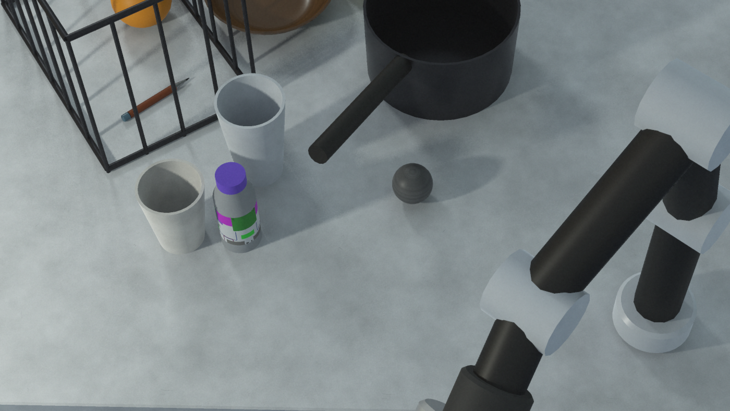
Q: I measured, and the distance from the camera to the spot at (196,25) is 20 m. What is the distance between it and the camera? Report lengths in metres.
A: Roughly 1.49 m. The 20 m figure must have the wrong number or unit.
